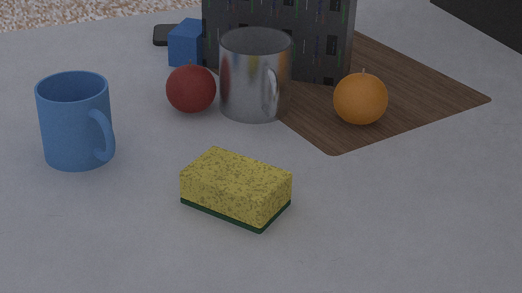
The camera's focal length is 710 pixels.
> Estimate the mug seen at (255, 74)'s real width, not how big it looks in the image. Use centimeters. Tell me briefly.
The physical width of the mug seen at (255, 74) comes out to 8.7 centimetres.
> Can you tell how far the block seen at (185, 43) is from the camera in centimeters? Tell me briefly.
The camera is separated from the block seen at (185, 43) by 97.2 centimetres.
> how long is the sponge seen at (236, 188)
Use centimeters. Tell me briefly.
Along its longest axis, the sponge seen at (236, 188) measures 11.1 centimetres.
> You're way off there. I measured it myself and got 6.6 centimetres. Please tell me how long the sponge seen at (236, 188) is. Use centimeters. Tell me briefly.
The longest visible dimension of the sponge seen at (236, 188) is 6.6 centimetres.
